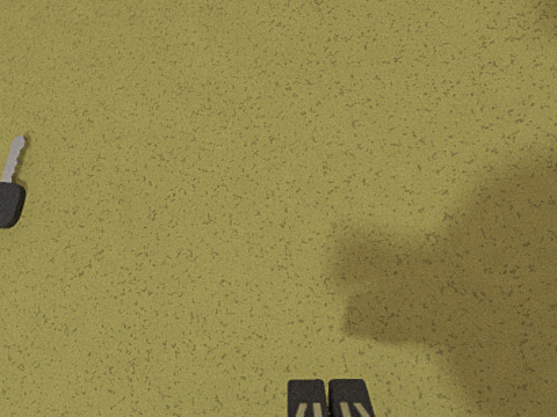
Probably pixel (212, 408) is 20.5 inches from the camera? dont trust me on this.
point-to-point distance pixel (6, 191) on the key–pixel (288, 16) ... 5.7 inches
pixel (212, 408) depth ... 6.4 inches
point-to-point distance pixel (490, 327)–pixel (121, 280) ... 5.2 inches
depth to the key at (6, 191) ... 8.6 inches
